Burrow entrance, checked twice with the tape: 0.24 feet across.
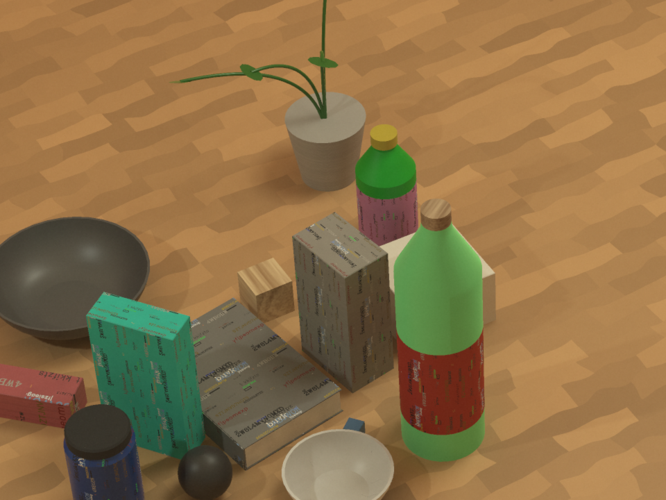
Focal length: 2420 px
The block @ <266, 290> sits 8.8 feet from the camera.
